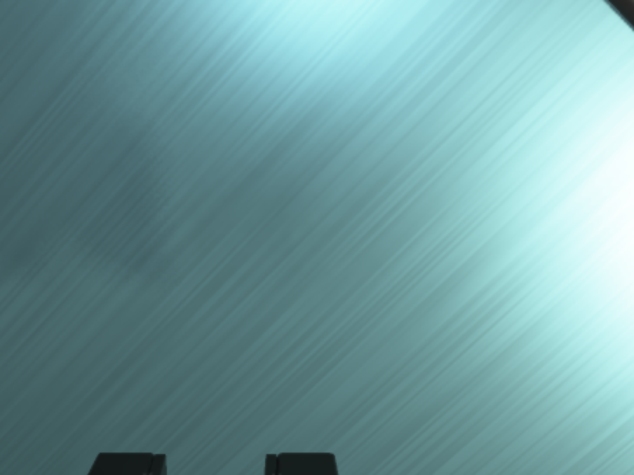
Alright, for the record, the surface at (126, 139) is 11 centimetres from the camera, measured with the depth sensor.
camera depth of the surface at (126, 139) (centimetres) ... 11
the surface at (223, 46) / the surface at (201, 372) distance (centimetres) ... 4
